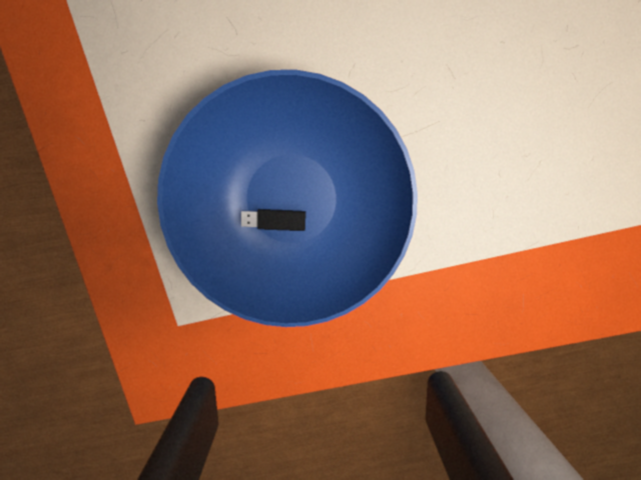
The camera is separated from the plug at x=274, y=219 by 27 cm.
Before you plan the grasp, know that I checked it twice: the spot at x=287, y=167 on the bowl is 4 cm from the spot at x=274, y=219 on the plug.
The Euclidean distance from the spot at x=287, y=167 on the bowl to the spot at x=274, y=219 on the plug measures 4 cm.
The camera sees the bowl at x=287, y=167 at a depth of 27 cm.
